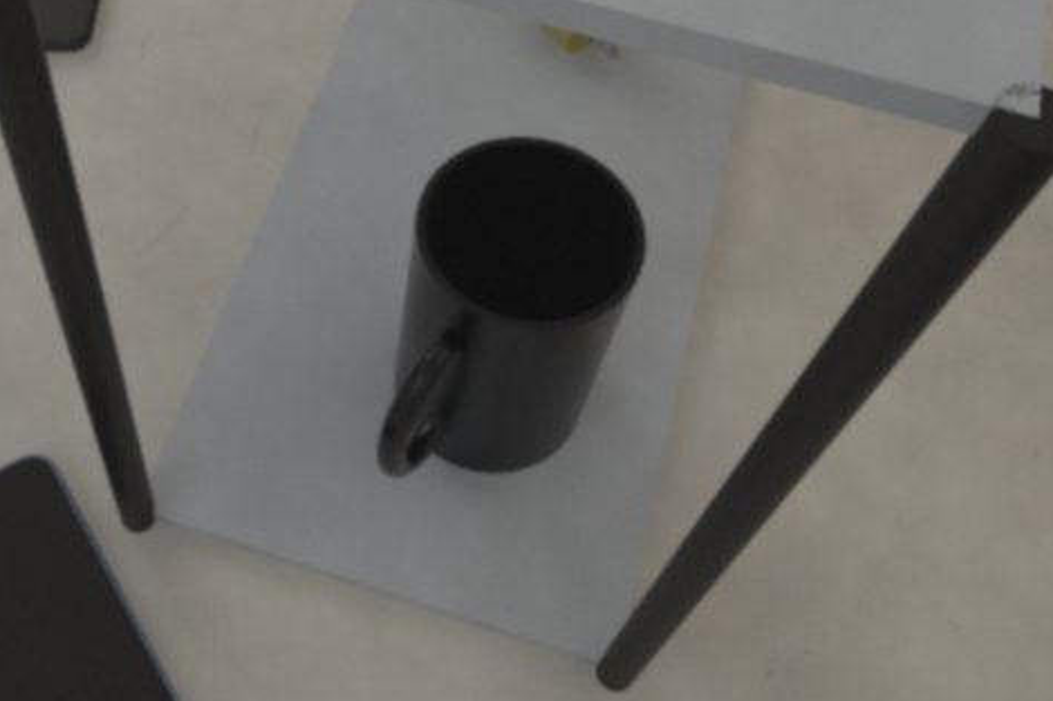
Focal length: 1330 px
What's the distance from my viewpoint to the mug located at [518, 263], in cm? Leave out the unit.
50.7
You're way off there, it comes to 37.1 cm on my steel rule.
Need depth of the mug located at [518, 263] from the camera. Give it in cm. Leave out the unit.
37.1
